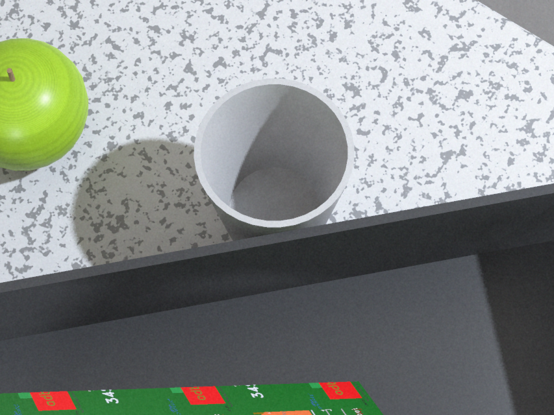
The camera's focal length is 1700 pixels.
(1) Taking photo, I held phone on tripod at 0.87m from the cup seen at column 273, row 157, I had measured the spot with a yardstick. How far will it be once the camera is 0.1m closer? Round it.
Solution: 0.77m
